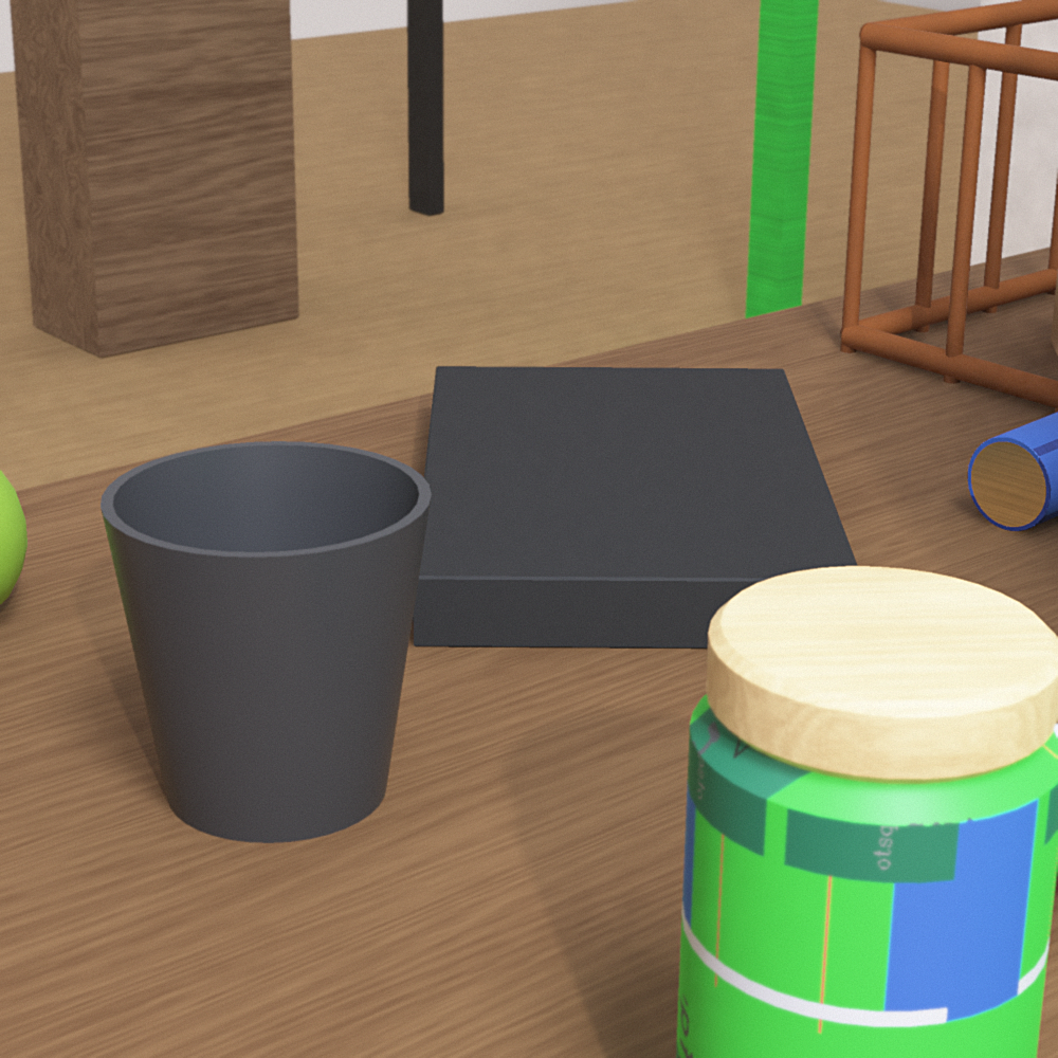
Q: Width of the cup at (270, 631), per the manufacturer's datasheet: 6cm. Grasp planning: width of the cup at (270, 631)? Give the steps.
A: Real size: about 6.0 cm, as given
So the width is 6.0 cm.
